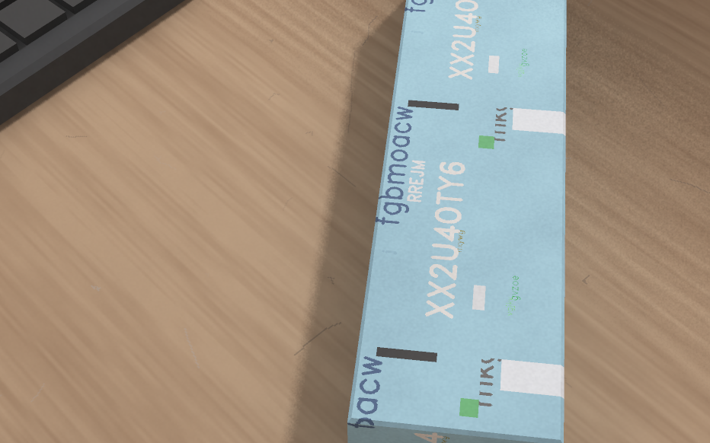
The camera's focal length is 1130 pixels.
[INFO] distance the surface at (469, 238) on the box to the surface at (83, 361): 10.5 cm.
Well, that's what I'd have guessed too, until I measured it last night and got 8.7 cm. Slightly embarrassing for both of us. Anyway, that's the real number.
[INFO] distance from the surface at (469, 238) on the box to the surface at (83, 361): 8.7 cm.
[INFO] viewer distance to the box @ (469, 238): 22 cm.
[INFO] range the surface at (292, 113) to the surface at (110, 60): 5.3 cm.
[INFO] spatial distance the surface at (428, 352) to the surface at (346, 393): 3.7 cm.
